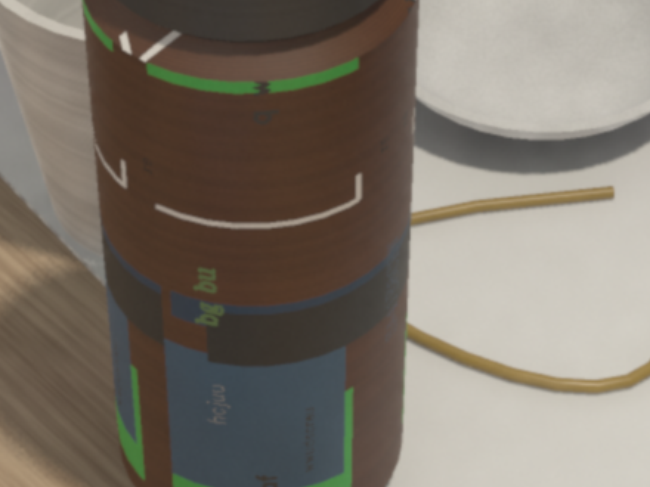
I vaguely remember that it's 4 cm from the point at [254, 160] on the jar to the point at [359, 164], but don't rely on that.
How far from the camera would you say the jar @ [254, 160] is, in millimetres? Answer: The camera sees the jar @ [254, 160] at a depth of 416 millimeters.
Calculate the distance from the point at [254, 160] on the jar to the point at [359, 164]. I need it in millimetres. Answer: The segment joining the point at [254, 160] on the jar and the point at [359, 164] has a length of 21 millimeters.
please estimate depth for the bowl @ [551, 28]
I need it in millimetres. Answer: The bowl @ [551, 28] sits 614 millimeters from the camera.
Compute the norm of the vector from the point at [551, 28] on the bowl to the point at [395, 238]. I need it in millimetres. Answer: A straight line from the point at [551, 28] on the bowl to the point at [395, 238] would be 178 millimeters long.
